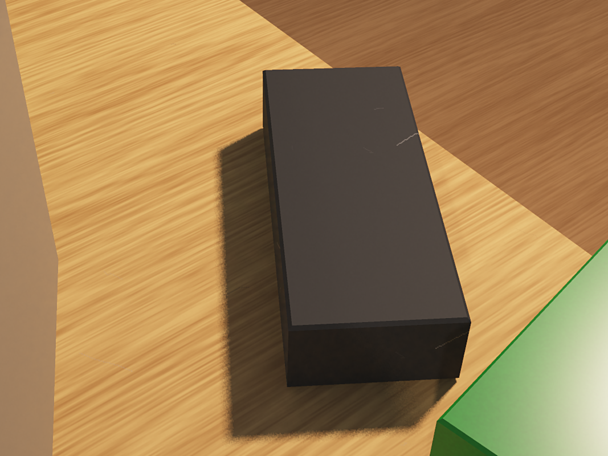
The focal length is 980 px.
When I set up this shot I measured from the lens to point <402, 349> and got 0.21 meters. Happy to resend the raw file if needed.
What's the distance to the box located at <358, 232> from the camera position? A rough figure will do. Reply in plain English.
The distance from the camera to the box located at <358, 232> is 0.22 meters.
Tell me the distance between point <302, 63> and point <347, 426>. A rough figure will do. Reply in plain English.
The distance from point <302, 63> to point <347, 426> is 0.14 meters.
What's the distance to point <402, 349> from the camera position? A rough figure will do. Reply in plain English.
The camera is separated from point <402, 349> by 0.21 meters.
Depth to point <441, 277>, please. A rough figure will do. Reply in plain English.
The distance between the lens and point <441, 277> is 0.21 meters.
